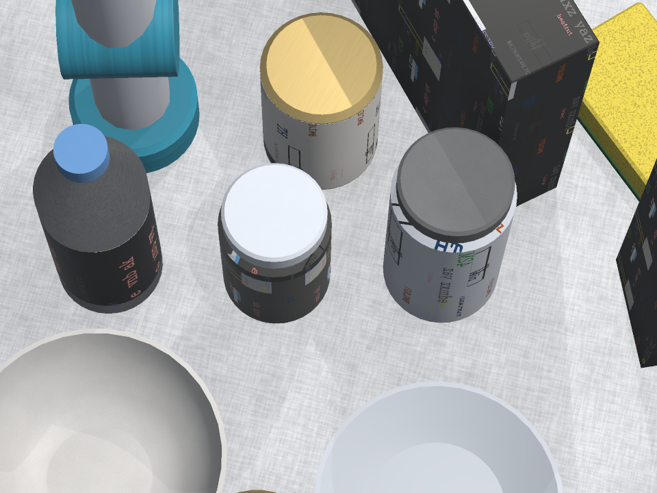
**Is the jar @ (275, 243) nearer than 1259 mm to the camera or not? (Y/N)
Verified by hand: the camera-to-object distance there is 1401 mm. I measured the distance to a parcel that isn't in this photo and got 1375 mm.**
N.

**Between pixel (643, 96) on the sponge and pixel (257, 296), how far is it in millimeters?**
342

